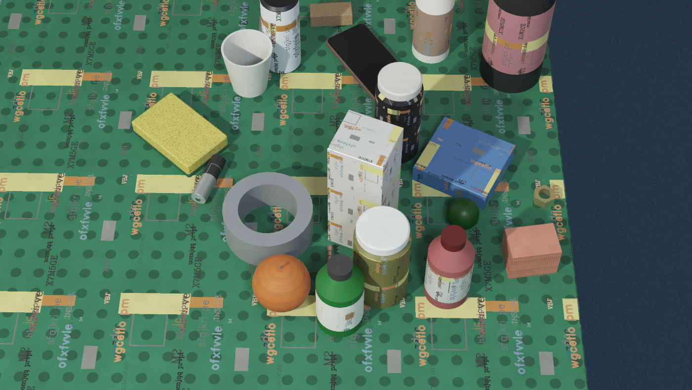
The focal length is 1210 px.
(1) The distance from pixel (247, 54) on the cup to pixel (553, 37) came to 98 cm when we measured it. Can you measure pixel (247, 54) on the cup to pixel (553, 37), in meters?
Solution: 0.98 m
